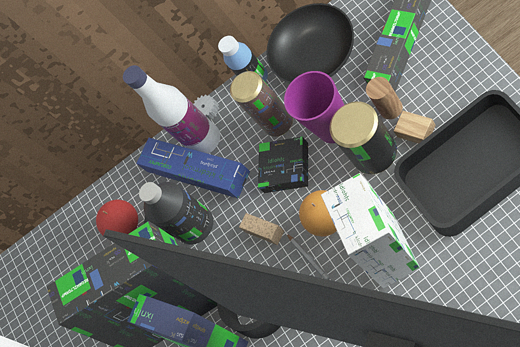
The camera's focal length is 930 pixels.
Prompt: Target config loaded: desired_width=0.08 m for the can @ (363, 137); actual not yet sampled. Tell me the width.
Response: 0.07 m

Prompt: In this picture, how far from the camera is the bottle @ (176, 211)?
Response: 1.38 m

